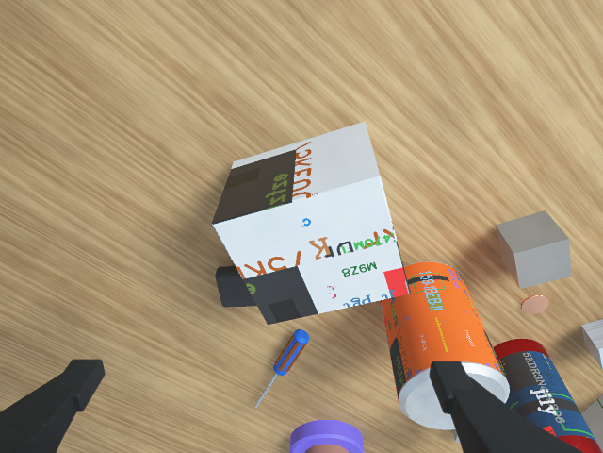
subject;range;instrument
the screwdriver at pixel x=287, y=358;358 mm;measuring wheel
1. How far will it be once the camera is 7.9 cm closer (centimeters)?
27.9 cm.
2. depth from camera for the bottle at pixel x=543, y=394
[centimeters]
Roughly 31.5 cm.
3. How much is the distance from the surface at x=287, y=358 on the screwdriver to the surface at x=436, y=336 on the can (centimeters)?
Roughly 14.8 cm.
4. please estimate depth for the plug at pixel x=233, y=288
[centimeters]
Roughly 31.6 cm.
